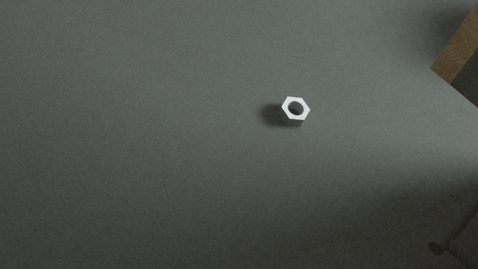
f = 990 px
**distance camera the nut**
The depth of the nut is 74 cm.

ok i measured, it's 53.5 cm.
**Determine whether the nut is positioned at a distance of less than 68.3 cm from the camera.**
Yes.

